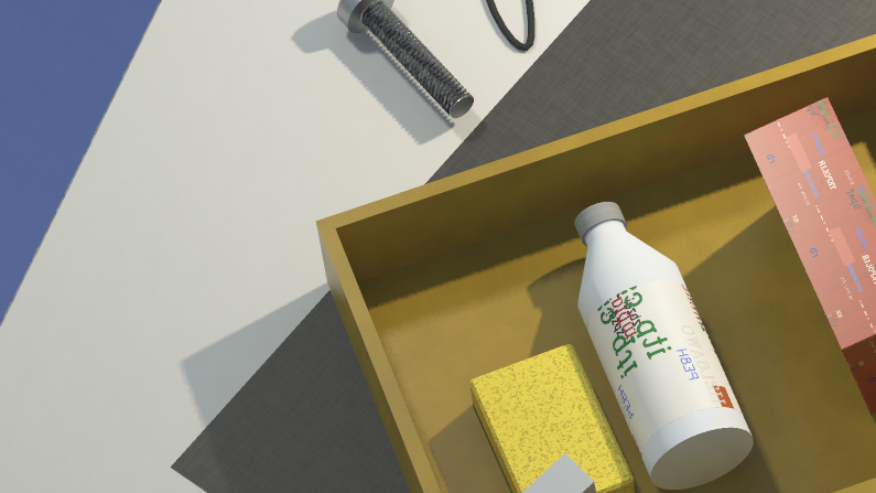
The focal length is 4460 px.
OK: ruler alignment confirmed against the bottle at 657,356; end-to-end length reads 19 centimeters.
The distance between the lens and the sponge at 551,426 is 271 centimeters.
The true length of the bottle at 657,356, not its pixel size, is 19 centimeters.
